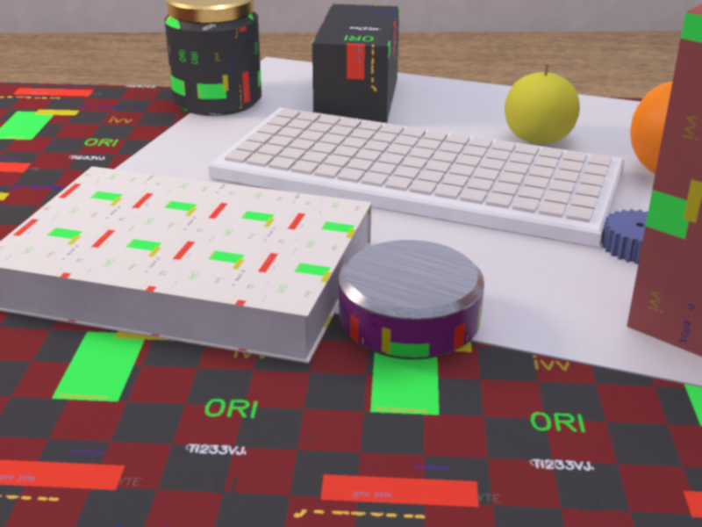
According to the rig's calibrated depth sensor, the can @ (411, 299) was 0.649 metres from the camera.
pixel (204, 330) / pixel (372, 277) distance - 0.127 metres
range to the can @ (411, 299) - 0.649 metres
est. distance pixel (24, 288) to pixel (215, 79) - 0.41 metres
